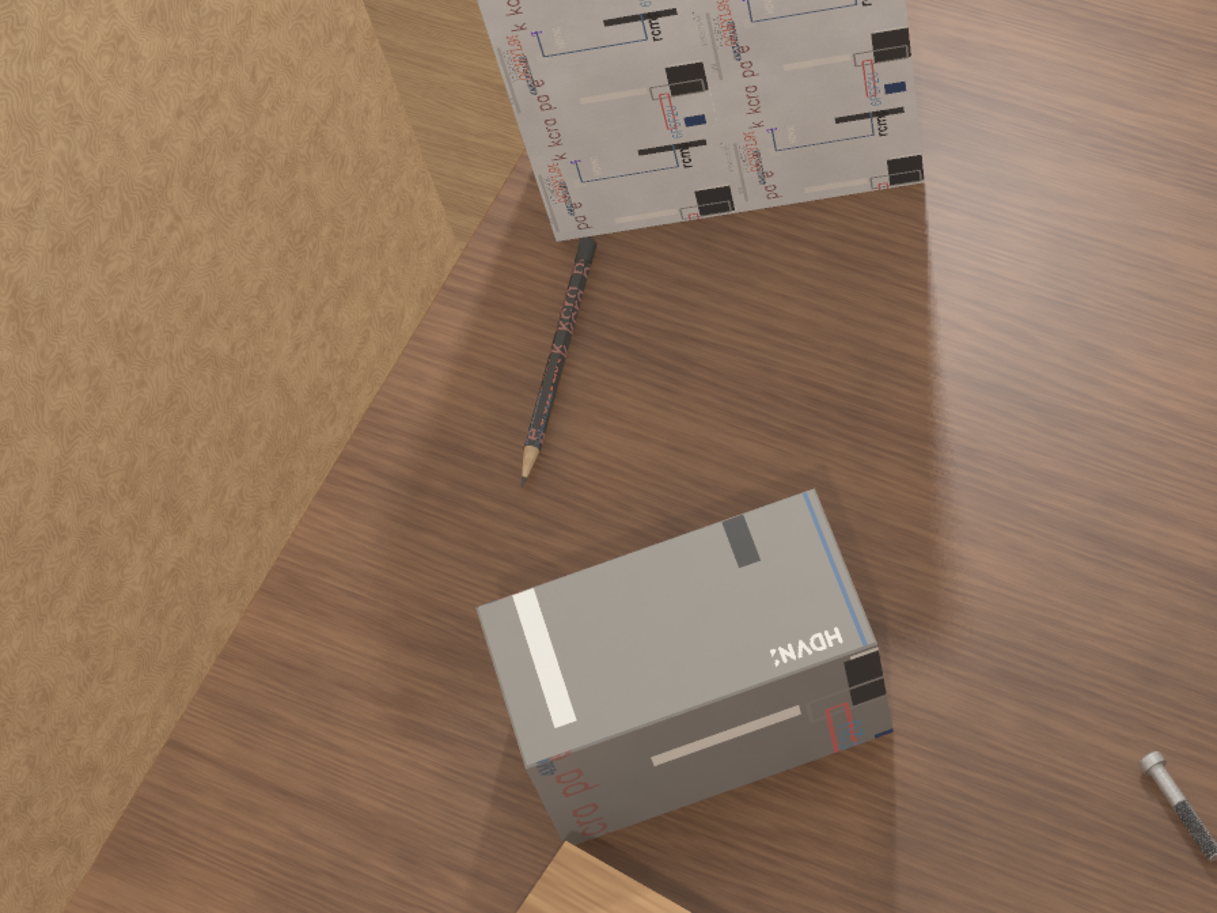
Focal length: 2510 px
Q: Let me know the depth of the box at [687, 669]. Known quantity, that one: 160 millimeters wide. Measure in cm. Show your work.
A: True span = 16.0 cm (as stated)
Edges: (513, 730), (862, 607)
Span in pixels = sqrt((862 - 513)^2 + (730 - 607)^2) = 370 px
Depth = focal length * true span / span in pixels = 2510 * 16.0 / 370 = 108.5 cm
